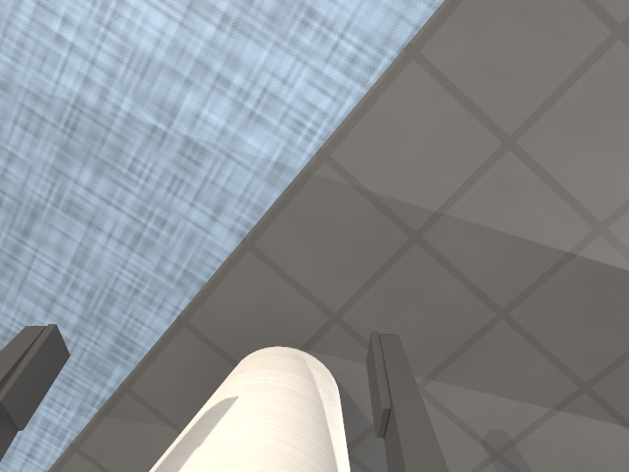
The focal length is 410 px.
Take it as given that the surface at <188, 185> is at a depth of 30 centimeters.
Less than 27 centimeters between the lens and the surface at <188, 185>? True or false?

False.

